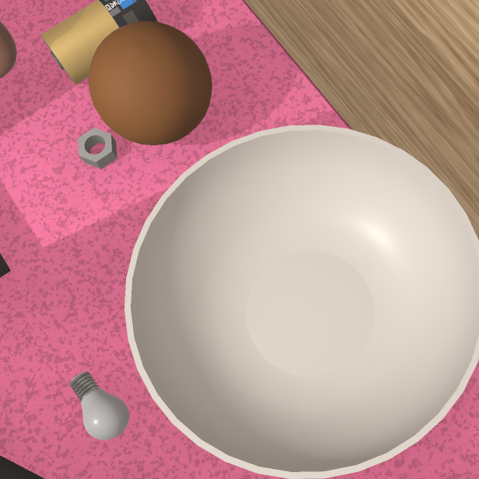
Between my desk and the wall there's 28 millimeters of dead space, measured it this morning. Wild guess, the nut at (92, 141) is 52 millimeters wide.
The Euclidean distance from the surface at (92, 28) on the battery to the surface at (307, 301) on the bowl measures 199 millimeters.
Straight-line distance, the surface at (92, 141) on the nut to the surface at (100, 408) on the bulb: 159 millimeters.
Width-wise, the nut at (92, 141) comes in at 21 millimeters.
